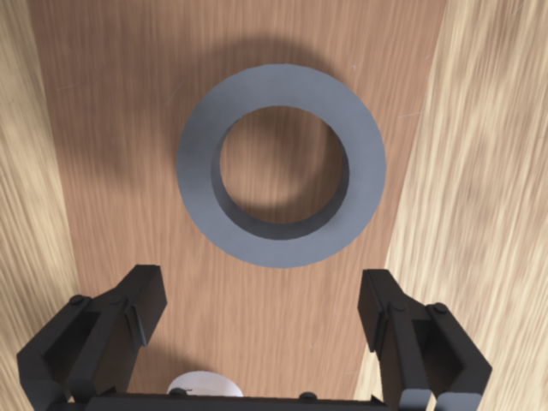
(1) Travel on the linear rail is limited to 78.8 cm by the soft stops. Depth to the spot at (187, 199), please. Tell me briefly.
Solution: Looks like 17.7 cm.
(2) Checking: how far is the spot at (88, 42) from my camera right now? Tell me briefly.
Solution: 17.2 cm, roughly.
